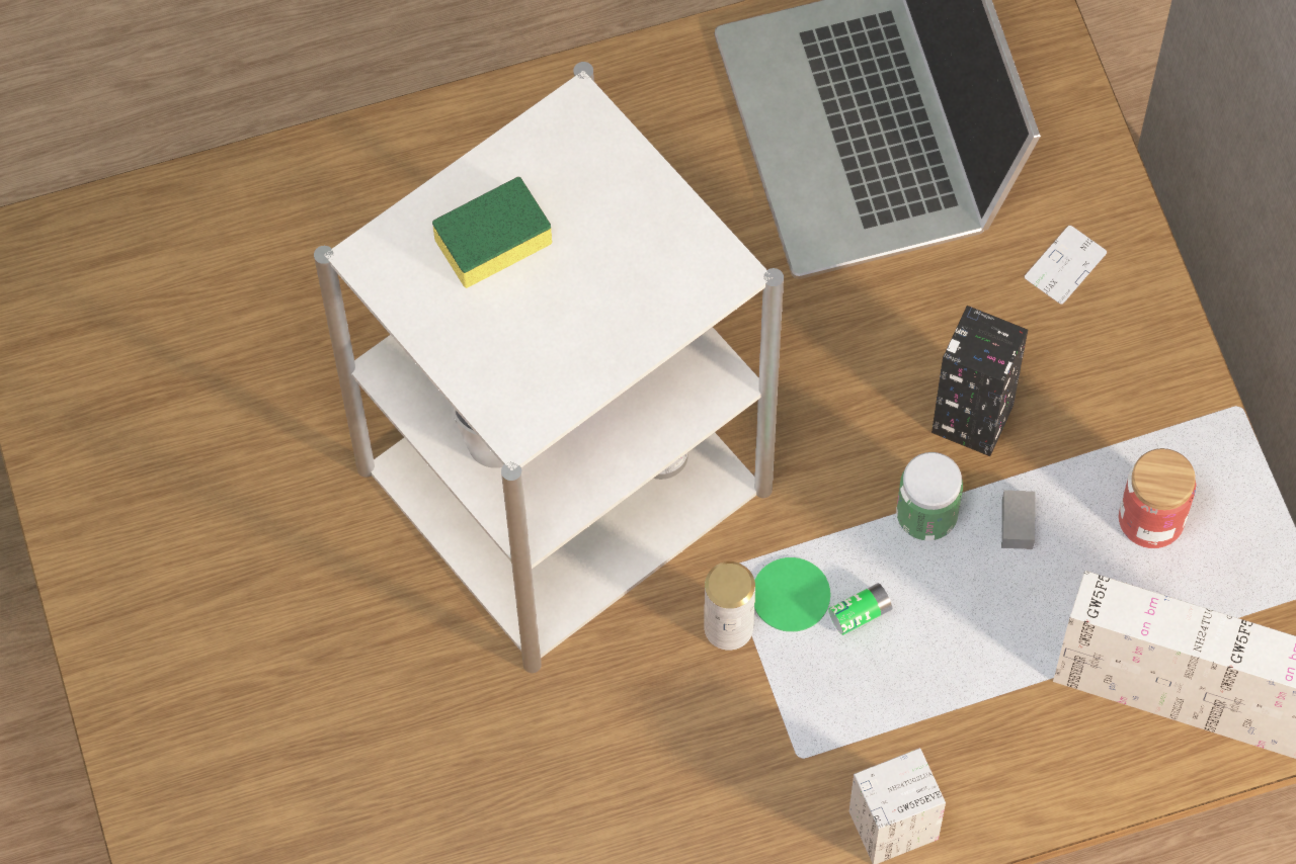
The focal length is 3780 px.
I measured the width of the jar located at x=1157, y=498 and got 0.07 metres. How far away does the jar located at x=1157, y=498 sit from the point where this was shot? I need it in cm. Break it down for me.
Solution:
Actual size ≈ 7.0 cm (from the question)
Endpoints: (1125, 489), (1190, 507)
Apparent size = √((1190 - 1125)² + (507 - 489)²) = 67 px
Distance = focal length × actual size / apparent size = 3780 × 7.0 / 67 = 394.9 cm
